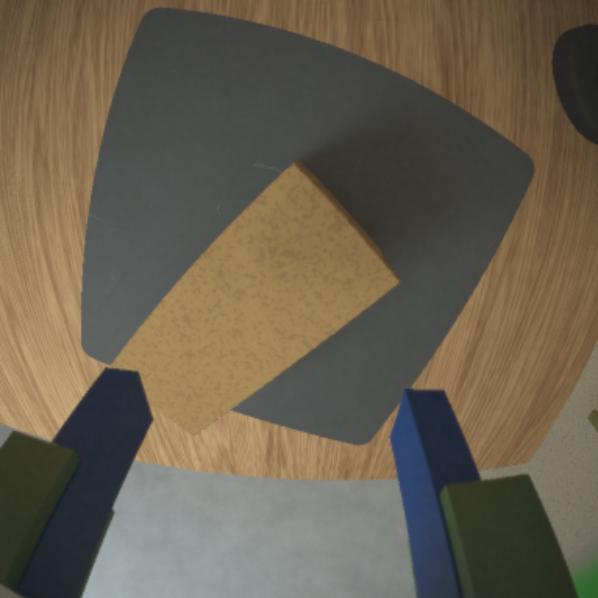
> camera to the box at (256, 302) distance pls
The box at (256, 302) is at a depth of 148 millimetres.
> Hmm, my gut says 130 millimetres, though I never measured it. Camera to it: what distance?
In camera coordinates, the box at (256, 302) has a depth of 148 millimetres.
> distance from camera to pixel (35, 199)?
The distance from the camera to pixel (35, 199) is 181 millimetres.
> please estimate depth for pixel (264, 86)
Along the camera's viewing axis, pixel (264, 86) is 156 millimetres out.
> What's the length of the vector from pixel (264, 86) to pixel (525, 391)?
Between pixel (264, 86) and pixel (525, 391), the distance is 311 millimetres.
